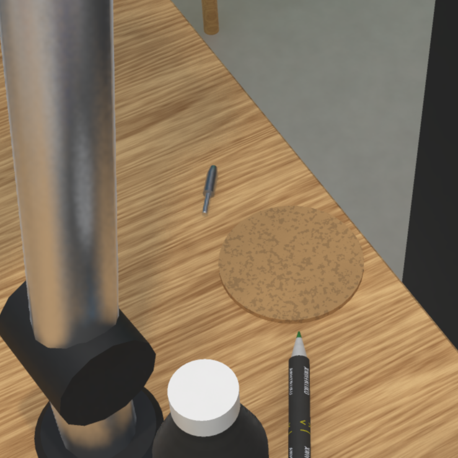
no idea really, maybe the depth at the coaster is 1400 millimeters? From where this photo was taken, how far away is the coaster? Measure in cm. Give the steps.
Physical size ≈ 9.2 cm
Opposite edges: (219, 264), (363, 264)
Size in pixels = 363 − 219 = 144 px
Focal length ≈ 1120 px
Depth = focal length × physical size ÷ size in pixels = 1120 × 9.2 ÷ 144 = 71.6 cm
